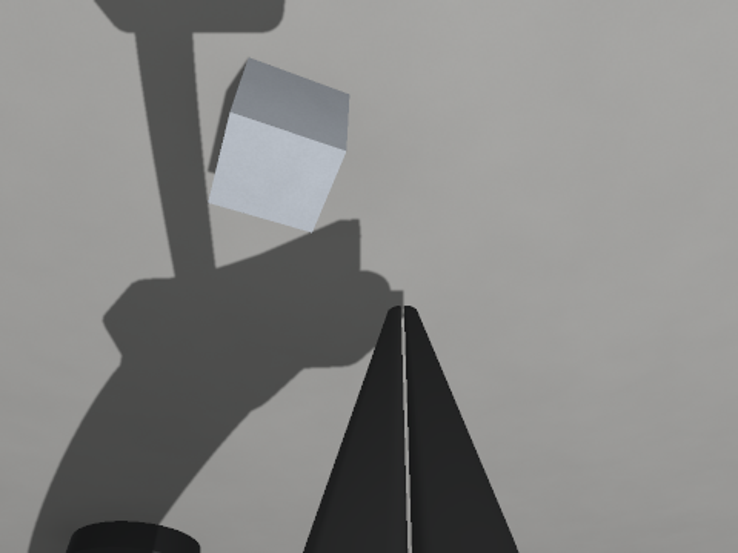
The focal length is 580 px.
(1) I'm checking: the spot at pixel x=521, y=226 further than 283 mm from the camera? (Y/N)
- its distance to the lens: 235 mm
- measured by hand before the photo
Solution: N
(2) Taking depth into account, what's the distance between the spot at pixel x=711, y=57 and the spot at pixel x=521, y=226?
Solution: 87 mm
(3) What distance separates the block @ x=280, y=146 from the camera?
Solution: 169 mm
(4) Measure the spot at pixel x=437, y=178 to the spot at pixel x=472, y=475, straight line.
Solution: 125 mm
